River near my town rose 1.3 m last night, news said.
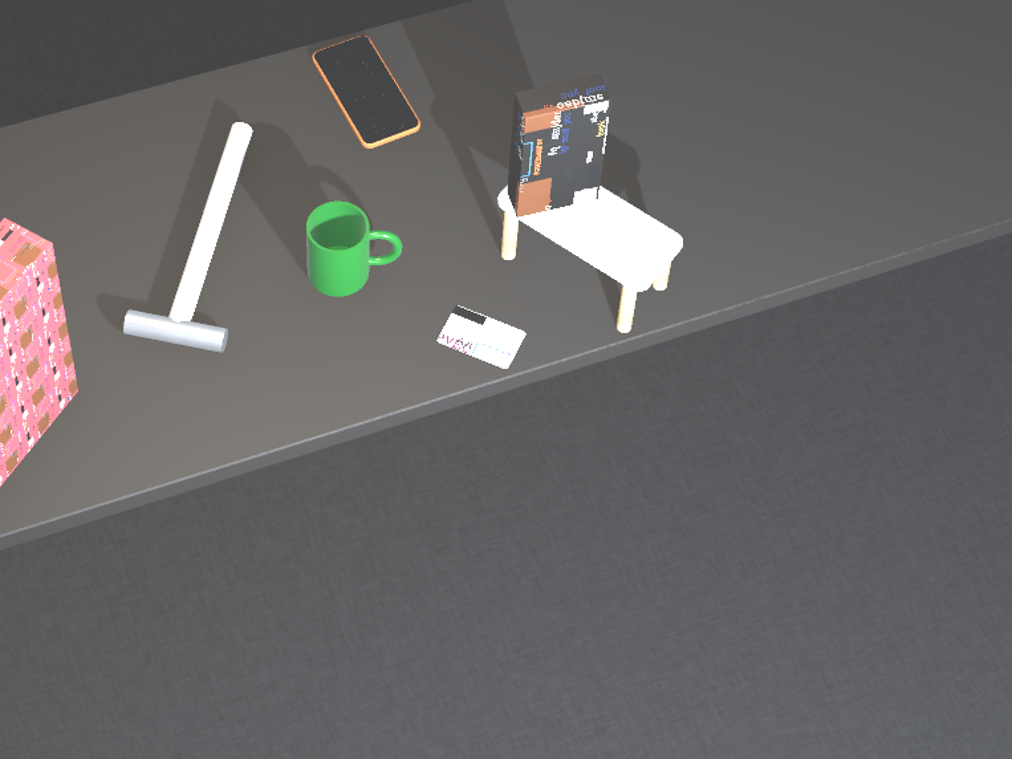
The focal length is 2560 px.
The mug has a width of 0.09 m.
